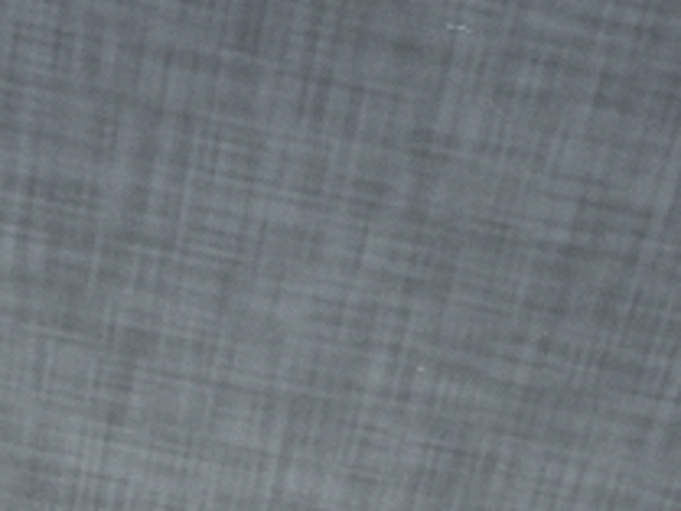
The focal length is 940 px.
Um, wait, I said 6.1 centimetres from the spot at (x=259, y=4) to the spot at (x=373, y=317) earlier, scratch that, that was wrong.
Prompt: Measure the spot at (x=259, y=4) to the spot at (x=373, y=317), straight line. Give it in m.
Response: ~0.072m.

